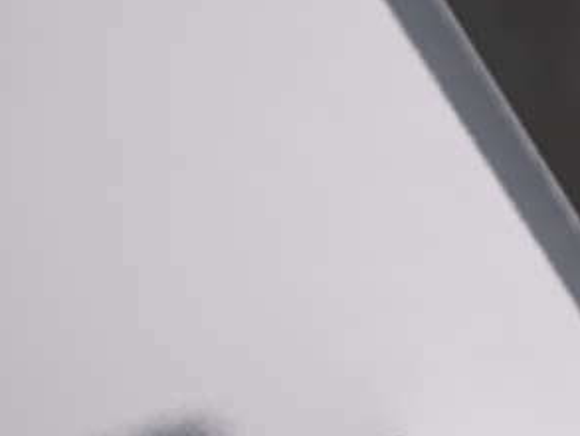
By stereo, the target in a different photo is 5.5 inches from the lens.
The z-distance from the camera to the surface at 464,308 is 7 inches.
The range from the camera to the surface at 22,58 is 8 inches.
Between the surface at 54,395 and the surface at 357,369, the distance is 3 inches.
